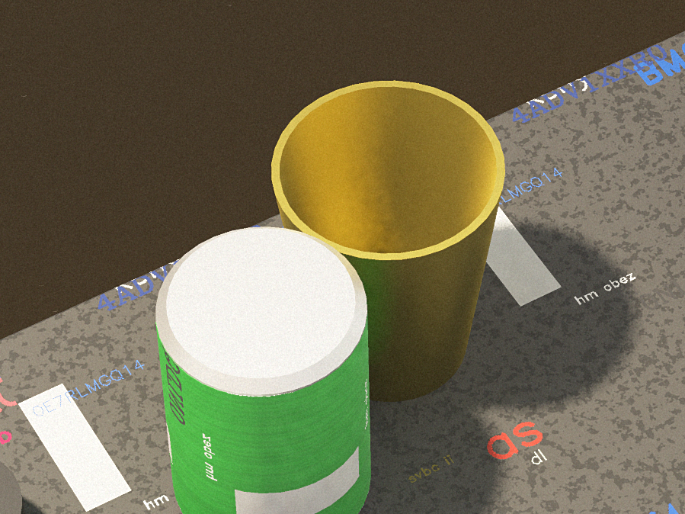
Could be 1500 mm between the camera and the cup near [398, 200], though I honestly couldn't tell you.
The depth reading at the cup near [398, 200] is 1258 mm.
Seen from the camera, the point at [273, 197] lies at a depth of 1594 mm.
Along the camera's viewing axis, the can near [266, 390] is 1128 mm out.
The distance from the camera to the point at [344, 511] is 1205 mm.
